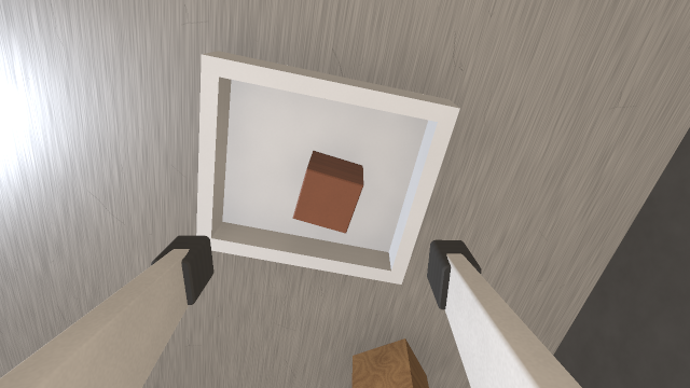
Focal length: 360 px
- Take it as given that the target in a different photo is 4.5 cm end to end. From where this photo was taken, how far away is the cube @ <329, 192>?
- Along the camera's viewing axis, the cube @ <329, 192> is 16.3 cm out.
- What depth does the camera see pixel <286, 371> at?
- The range from the camera to pixel <286, 371> is 25.6 cm.
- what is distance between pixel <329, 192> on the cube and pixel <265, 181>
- A straight line from pixel <329, 192> on the cube to pixel <265, 181> would be 4.5 cm long.
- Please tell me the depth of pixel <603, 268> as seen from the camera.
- Relative to the camera, pixel <603, 268> sits at a depth of 21.1 cm.
